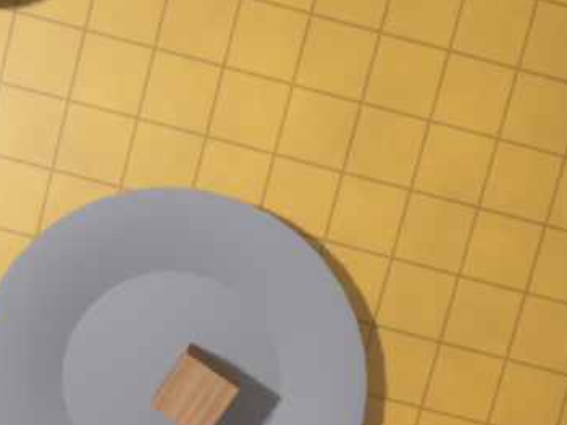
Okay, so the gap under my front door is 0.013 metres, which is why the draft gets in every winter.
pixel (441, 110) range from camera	0.418 metres
